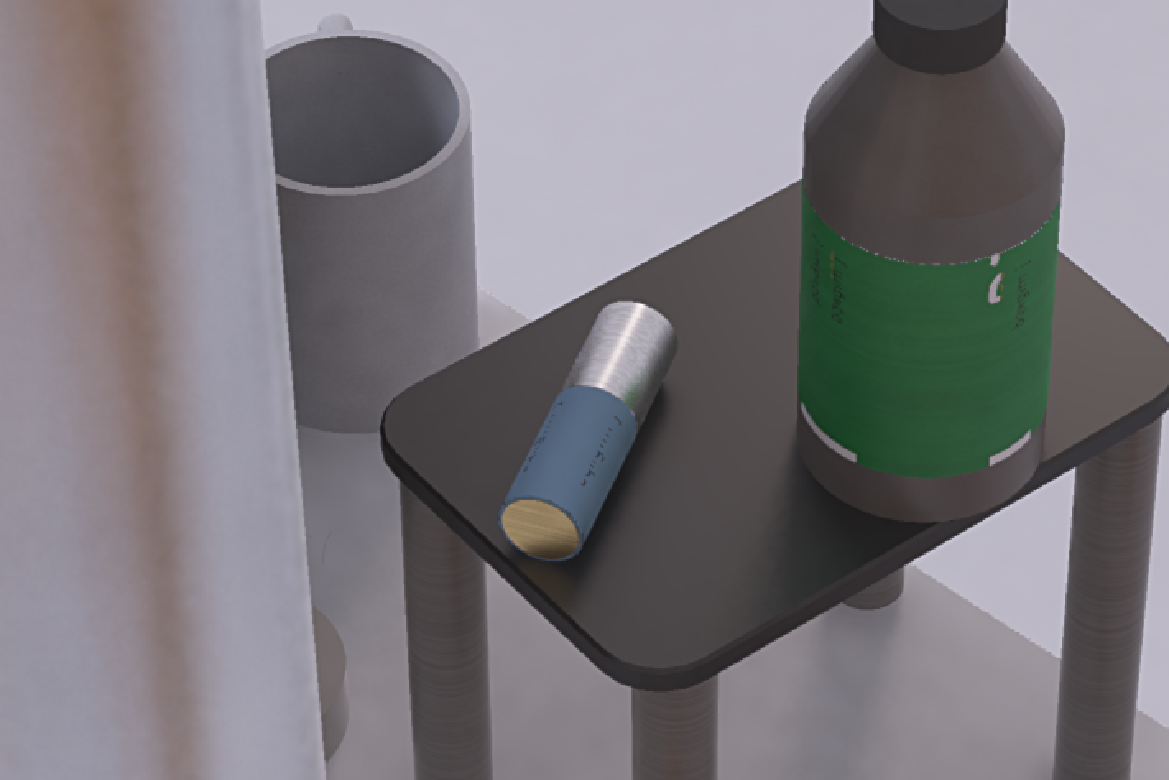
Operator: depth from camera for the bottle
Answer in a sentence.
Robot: The distance from the camera to the bottle is 1.23 m.
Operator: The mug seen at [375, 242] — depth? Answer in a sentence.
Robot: The depth at the mug seen at [375, 242] is 1.47 m.
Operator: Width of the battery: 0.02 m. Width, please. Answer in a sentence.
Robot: The width of the battery is 0.02 m.
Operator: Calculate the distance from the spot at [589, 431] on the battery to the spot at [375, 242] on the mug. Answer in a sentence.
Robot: A string stretched from the spot at [589, 431] on the battery to the spot at [375, 242] on the mug would measure 0.2 m.
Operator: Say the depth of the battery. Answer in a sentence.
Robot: Measured from the camera, the battery is 1.24 m away.
